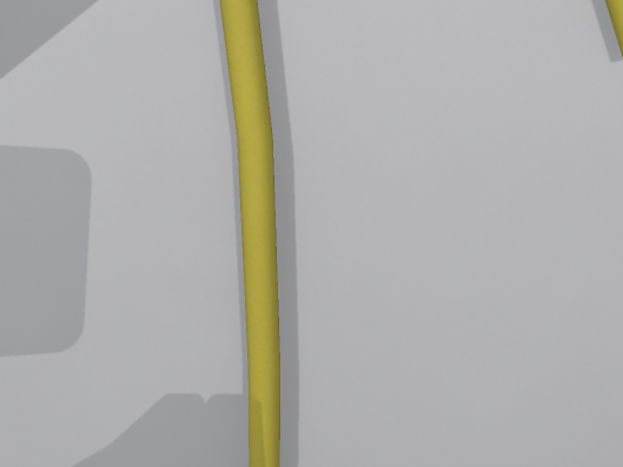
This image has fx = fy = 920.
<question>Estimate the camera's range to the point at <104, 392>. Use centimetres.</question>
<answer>~20.7 centimeters</answer>
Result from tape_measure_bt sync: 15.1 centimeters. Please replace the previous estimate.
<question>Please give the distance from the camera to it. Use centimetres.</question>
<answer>15.1 centimeters</answer>
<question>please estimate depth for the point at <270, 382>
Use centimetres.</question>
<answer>~14.3 centimeters</answer>
